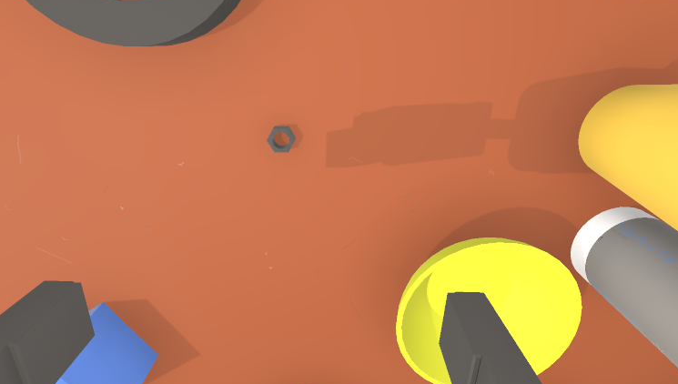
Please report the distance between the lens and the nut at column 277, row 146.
It's about 204 millimetres away.
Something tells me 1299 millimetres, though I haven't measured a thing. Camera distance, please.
204 millimetres.
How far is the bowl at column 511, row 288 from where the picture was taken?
About 238 millimetres.
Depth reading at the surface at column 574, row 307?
The depth is 206 millimetres.
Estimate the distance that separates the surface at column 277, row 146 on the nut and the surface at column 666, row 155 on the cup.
Just about 168 millimetres.
